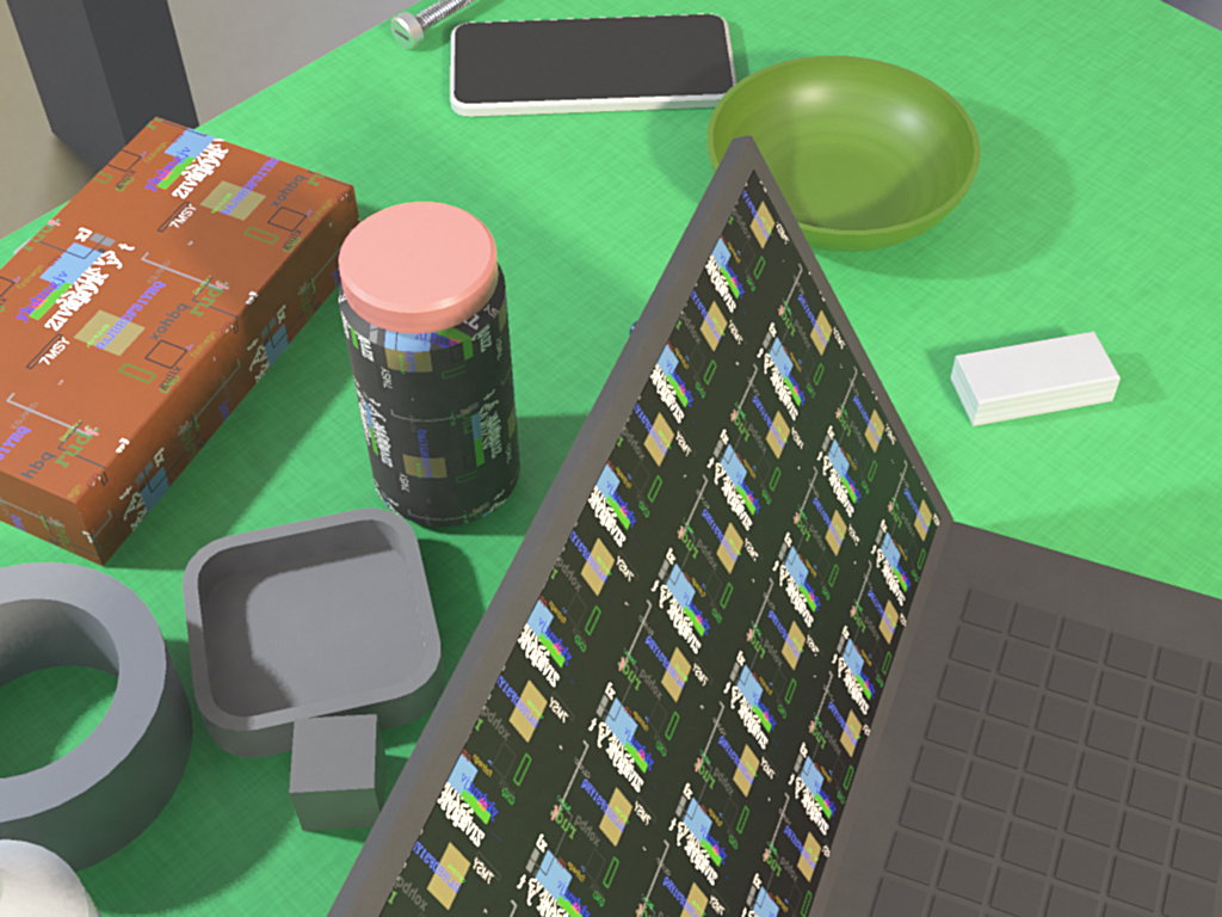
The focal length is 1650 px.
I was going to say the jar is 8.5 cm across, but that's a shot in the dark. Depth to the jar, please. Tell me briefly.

Approximately 61.5 cm.

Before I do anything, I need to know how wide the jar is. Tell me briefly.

Close to 6.1 cm.

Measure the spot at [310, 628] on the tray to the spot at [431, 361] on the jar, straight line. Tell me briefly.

Looks like 13 cm.

